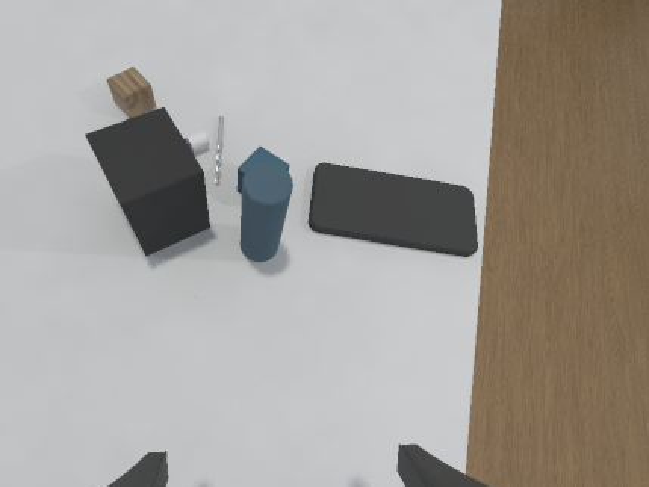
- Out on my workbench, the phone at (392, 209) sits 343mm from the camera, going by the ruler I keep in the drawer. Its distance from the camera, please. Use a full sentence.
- The z-distance from the camera to the phone at (392, 209) is 343mm.
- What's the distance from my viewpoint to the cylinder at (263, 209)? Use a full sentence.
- The distance between the lens and the cylinder at (263, 209) is 232mm.
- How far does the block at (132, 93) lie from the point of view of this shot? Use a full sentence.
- Relative to the camera, the block at (132, 93) sits at a depth of 318mm.
